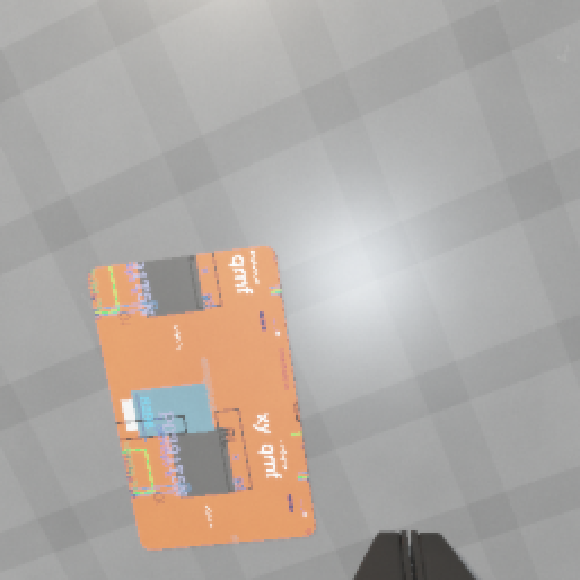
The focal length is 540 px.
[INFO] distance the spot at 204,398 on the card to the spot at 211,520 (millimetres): 38
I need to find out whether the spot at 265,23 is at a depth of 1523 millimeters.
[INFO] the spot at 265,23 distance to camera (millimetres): 149
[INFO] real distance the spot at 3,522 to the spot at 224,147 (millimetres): 133
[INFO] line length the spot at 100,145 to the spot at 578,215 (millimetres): 130
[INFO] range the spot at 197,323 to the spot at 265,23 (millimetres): 81
